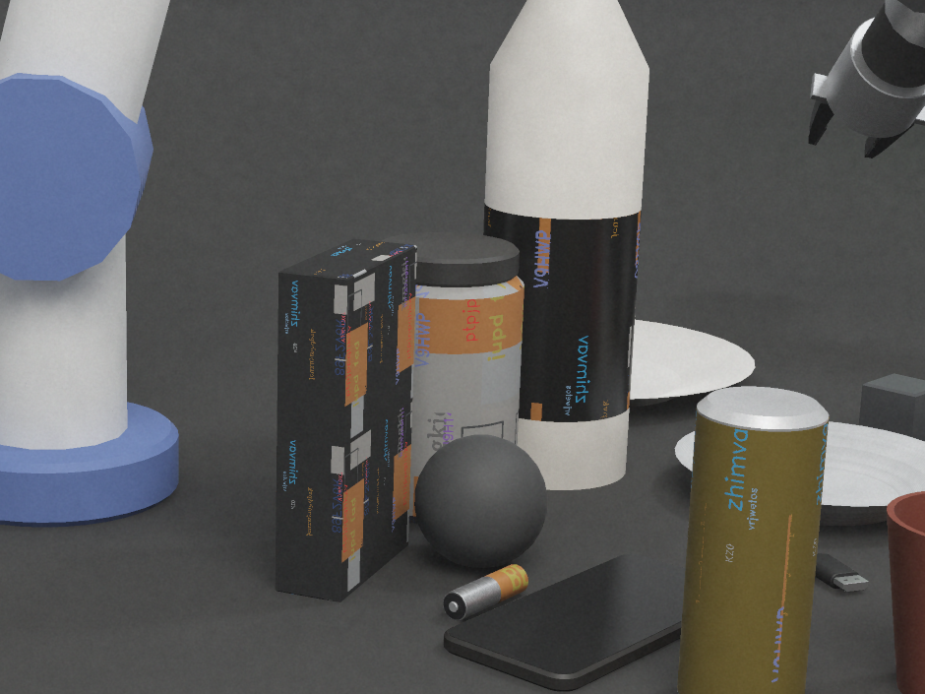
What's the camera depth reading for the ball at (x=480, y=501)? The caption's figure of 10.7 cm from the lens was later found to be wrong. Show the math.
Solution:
Real span ≈ 6.5 cm
Edges: (414, 501), (547, 501)
Span in pixels = 547 - 414 = 133 px
Focal length ≈ 1980 px
Depth = focal length * real span / span in pixels = 1980 * 6.5 / 133 = 96.8 cm
